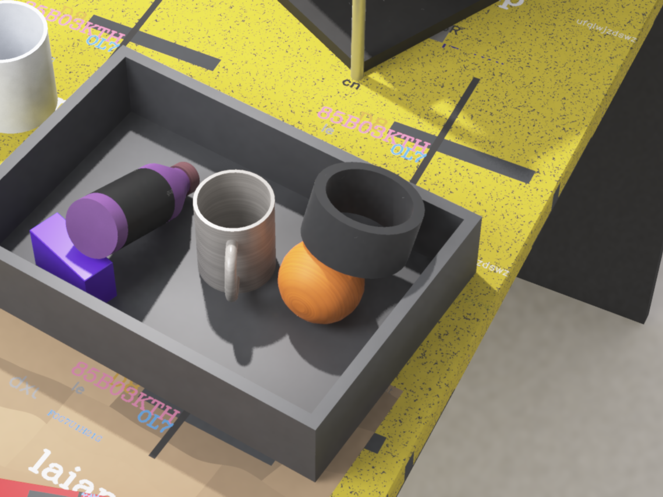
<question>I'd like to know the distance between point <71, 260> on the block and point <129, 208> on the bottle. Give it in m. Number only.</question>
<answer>0.07</answer>
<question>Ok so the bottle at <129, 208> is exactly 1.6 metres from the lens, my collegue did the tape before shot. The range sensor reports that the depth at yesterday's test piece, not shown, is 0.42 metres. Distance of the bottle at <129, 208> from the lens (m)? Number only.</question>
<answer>1.6</answer>
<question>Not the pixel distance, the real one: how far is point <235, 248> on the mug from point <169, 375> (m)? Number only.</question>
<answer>0.12</answer>
